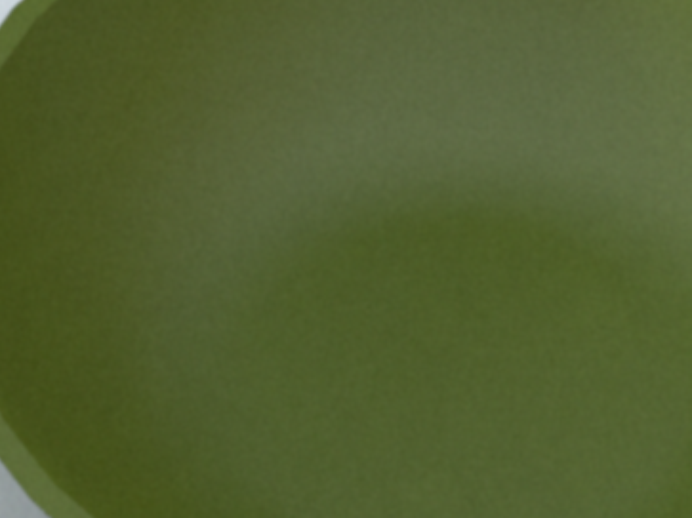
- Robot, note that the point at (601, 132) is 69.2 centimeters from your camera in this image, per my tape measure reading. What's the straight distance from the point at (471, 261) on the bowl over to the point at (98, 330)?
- about 5.1 centimeters
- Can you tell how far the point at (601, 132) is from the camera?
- 69.2 centimeters
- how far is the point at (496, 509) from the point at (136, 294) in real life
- about 5.4 centimeters
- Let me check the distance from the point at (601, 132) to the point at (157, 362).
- about 6.8 centimeters
